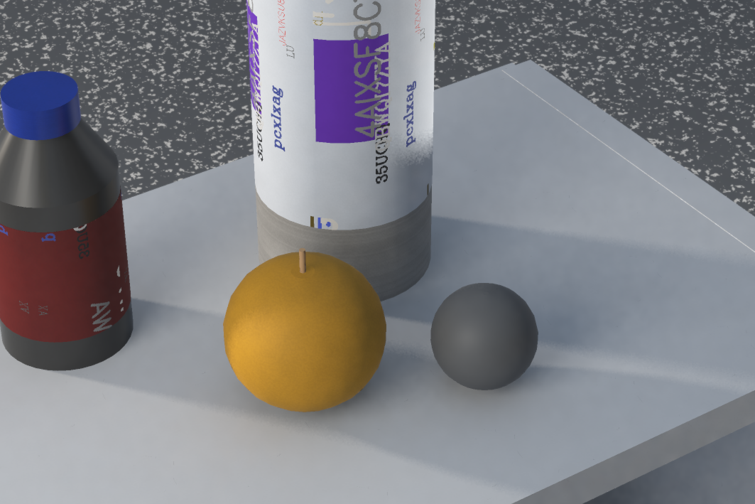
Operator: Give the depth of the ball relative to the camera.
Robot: approx. 76.9 cm
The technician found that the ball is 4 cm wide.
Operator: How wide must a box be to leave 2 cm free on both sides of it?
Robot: 8 cm
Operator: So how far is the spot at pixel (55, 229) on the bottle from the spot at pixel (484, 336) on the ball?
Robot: approx. 16.3 cm
